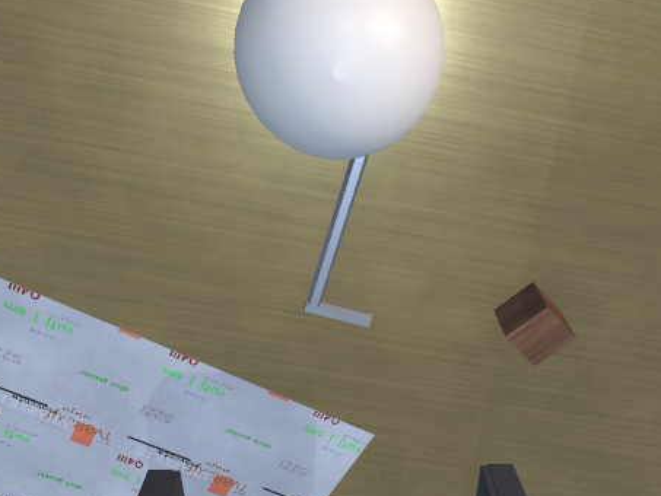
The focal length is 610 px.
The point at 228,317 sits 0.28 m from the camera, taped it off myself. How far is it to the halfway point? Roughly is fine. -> It works out to 0.14 m.
